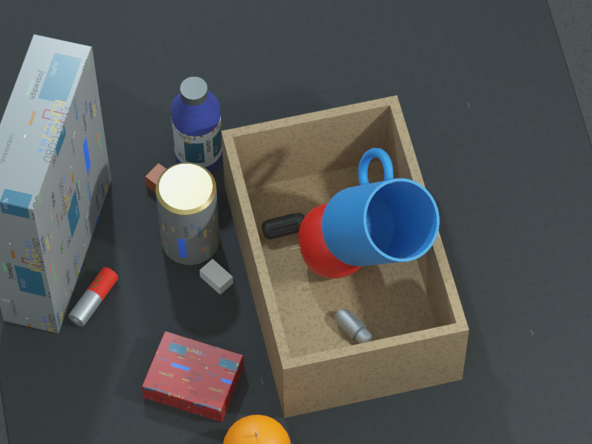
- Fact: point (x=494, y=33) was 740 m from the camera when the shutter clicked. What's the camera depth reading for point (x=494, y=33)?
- That 740 m doesn't fit this picture. I'd estimate 2.75 m.
